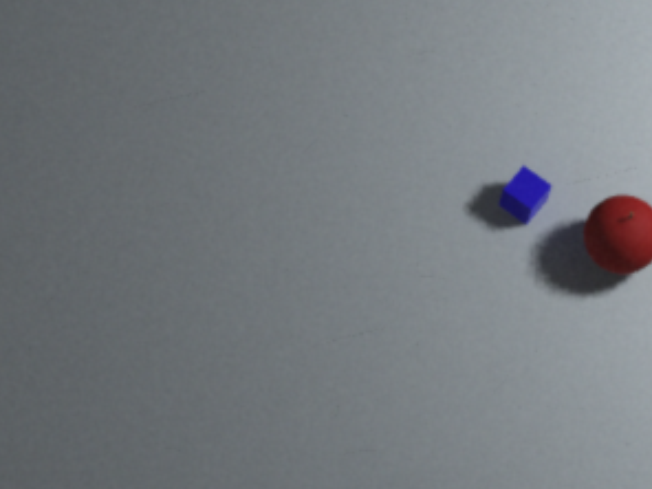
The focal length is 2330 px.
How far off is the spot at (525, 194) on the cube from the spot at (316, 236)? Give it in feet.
Approximately 0.6 feet
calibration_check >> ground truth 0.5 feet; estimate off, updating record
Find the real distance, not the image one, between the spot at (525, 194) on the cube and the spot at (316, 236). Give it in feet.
0.5 feet
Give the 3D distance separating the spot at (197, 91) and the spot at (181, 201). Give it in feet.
Approximately 0.3 feet
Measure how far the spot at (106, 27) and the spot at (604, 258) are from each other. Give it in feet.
Approximately 1.3 feet
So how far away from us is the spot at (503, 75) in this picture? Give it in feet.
Approximately 5.7 feet
